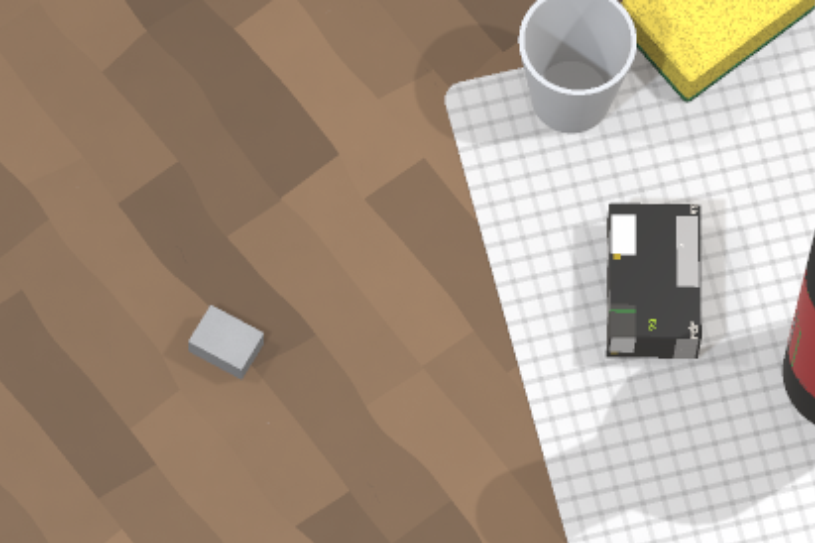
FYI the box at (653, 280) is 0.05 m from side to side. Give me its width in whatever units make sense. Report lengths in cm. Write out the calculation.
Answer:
Physical size ≈ 5.0 cm, as given
Answer: 5.0 cm
